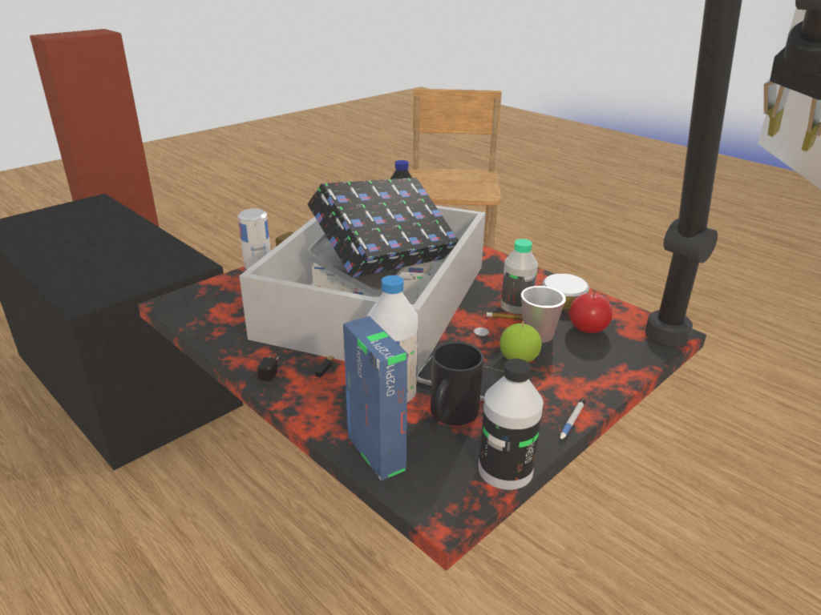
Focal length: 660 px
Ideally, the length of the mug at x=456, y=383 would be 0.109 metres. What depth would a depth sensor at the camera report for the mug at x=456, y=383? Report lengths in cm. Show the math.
Real size: about 11.5 cm
Endpoints: (454, 424), (458, 342)
Apparent size = sqrt((458 - 454)^2 + (424 - 342)^2) = 82 px
Distance from the camera = focal length * real size / apparent size = 660 * 11.5 / 82 = 92.6 cm
